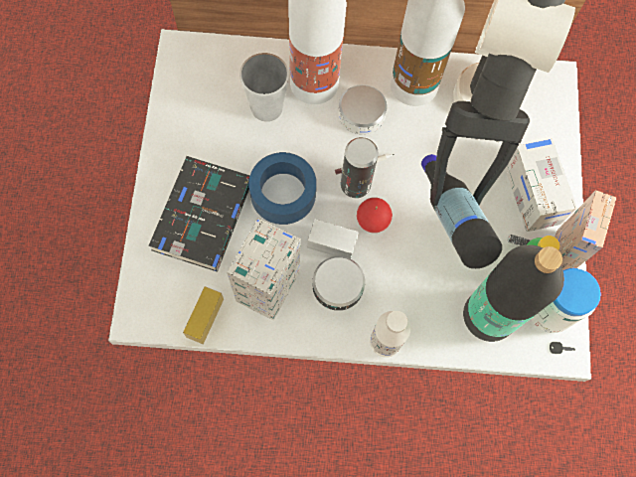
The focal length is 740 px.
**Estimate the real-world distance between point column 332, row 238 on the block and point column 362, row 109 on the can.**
about 24.7 centimetres

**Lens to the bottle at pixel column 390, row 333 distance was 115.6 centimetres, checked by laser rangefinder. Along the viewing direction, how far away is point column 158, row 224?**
about 132 centimetres

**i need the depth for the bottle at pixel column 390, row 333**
115.6 centimetres

